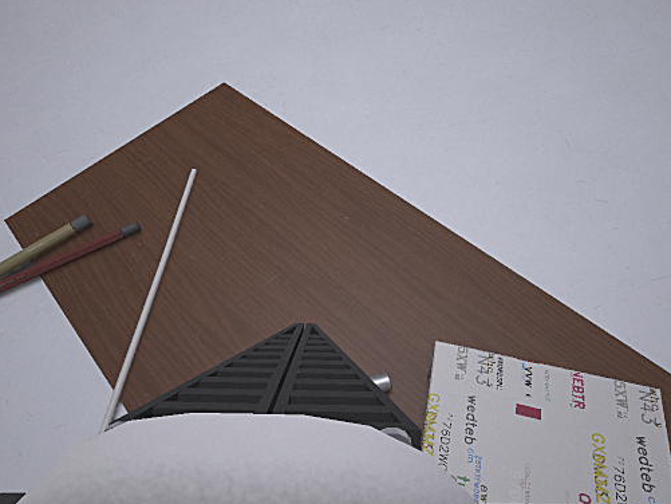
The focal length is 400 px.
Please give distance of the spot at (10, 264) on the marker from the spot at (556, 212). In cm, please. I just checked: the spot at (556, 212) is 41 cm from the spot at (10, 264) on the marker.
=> 41 cm
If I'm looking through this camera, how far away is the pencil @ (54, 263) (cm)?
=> ~29.7 cm
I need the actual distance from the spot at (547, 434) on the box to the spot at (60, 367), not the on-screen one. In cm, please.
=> ~29.2 cm
